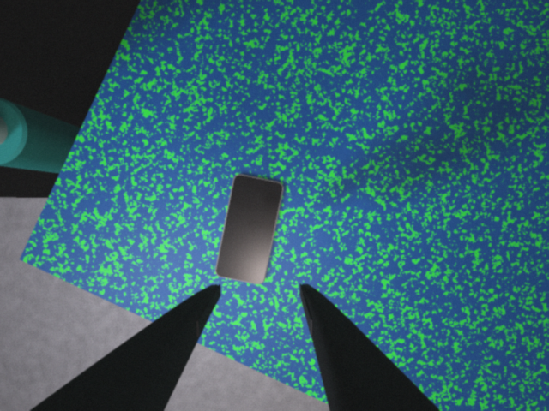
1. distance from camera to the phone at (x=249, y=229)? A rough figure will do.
28 centimeters
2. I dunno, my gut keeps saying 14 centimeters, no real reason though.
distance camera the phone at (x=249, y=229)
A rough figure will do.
28 centimeters
